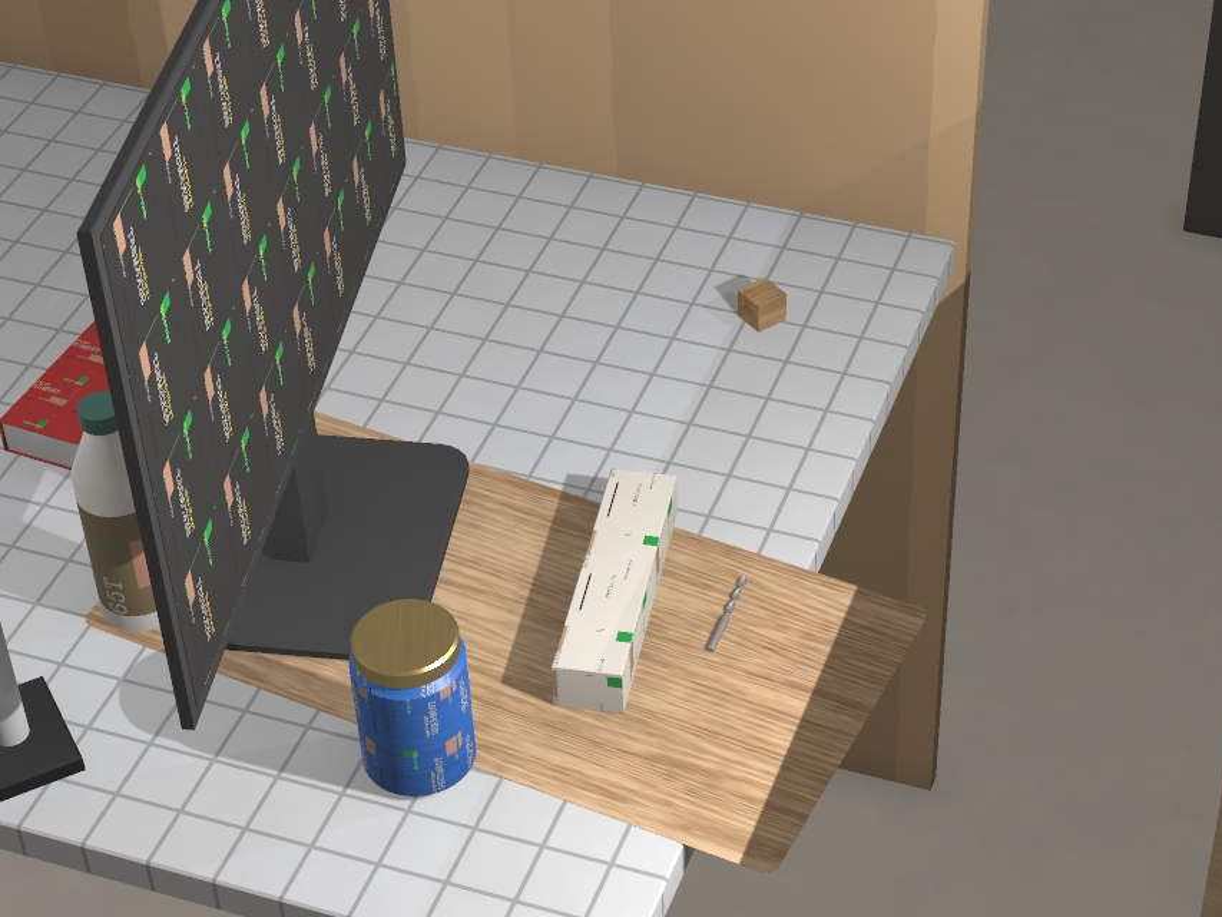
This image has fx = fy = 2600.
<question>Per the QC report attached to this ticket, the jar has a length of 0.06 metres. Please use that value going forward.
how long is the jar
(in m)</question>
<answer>0.06 metres</answer>
